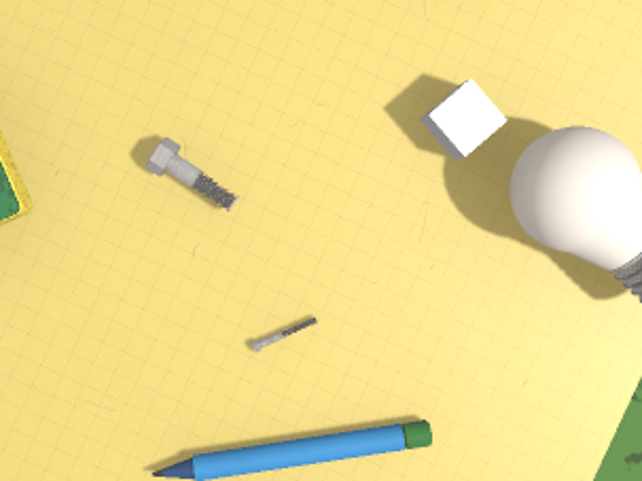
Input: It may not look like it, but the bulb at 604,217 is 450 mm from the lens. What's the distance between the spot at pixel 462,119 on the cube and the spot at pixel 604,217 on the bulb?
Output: Roughly 83 mm.
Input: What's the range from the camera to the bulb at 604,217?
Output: 450 mm.
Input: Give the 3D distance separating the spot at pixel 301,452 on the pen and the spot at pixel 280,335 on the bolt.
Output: Roughly 62 mm.
